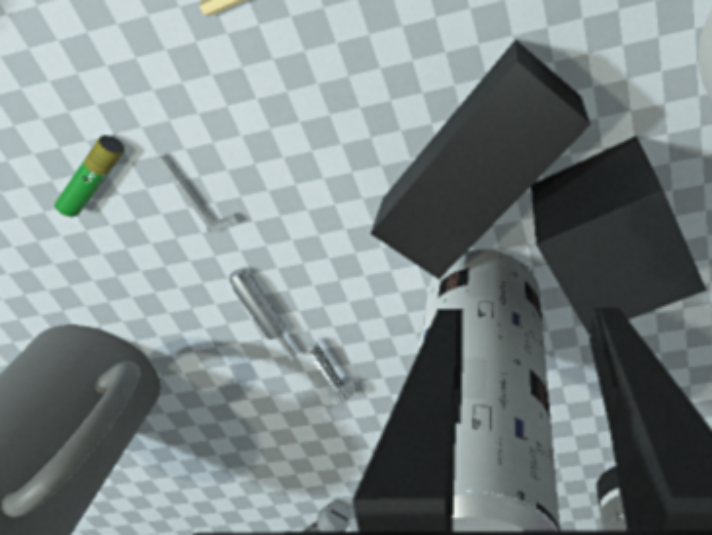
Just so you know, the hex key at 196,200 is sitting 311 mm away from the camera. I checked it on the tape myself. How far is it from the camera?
311 mm

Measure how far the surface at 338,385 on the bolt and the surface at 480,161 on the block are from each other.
174 mm

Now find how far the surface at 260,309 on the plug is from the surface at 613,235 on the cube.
189 mm

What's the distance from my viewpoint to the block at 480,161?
234 mm

